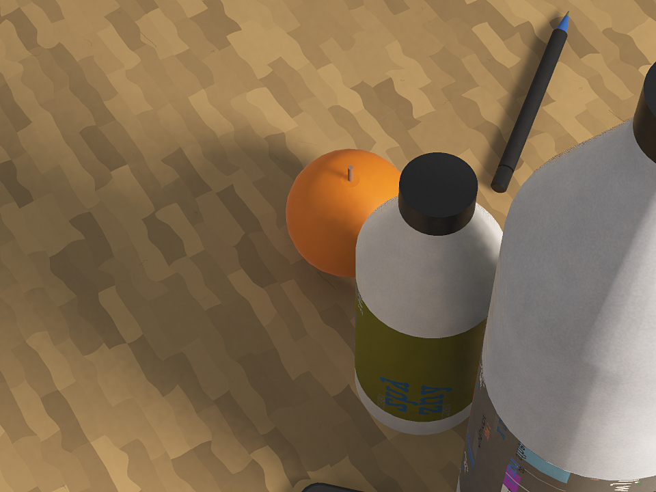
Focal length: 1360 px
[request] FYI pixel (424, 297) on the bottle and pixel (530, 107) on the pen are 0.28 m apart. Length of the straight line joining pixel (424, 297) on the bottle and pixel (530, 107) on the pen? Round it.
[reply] 0.28 m.
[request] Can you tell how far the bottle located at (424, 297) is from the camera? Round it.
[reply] 0.67 m.
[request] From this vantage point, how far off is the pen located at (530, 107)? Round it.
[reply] 0.91 m.
